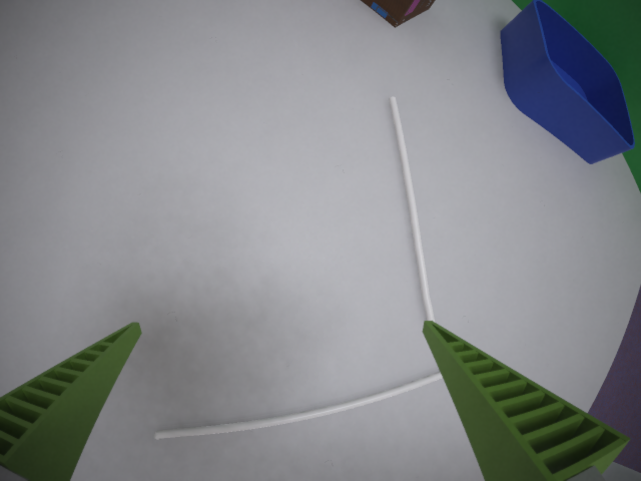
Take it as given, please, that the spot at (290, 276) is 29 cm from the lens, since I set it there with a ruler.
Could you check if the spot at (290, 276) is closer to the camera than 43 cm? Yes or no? Yes.
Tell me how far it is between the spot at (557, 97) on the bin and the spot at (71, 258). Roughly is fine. 62 cm.
